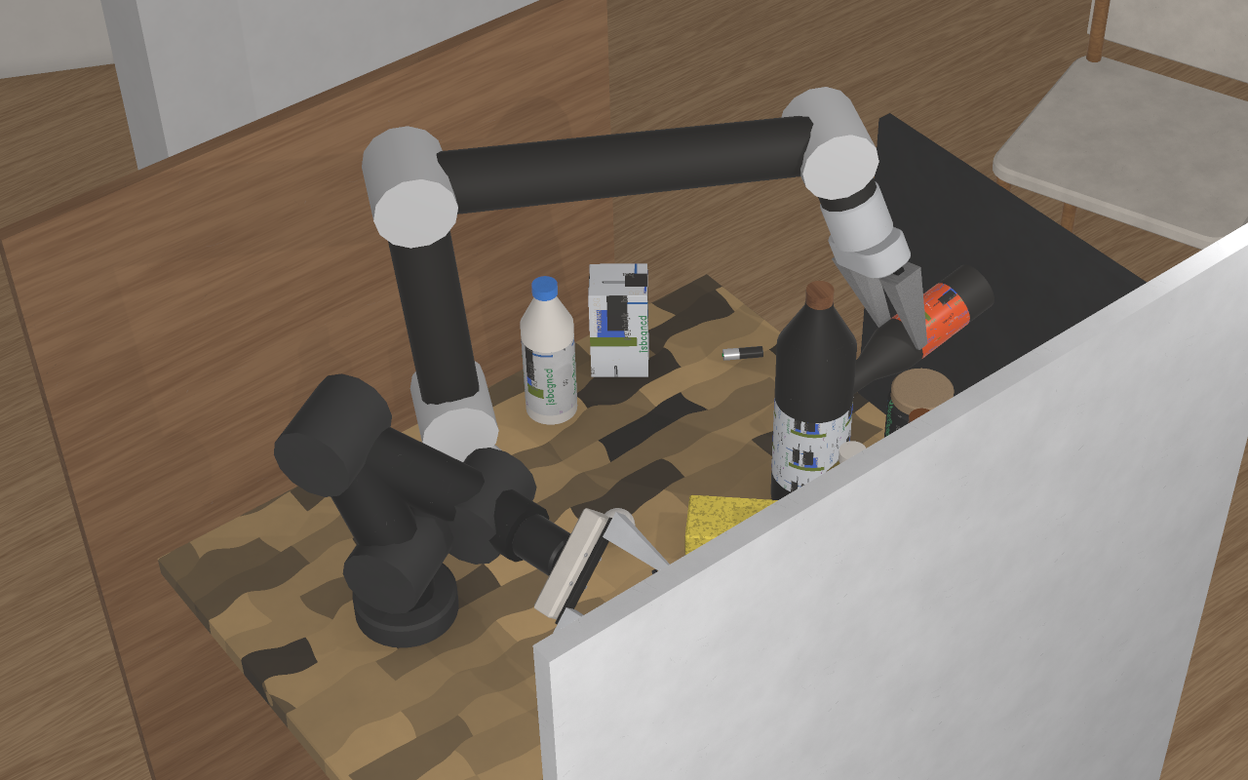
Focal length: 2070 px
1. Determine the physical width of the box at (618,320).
Close to 0.07m.
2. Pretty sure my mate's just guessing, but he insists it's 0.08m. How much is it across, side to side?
Something like 0.07m.
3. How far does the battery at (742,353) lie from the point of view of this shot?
About 2.59m.
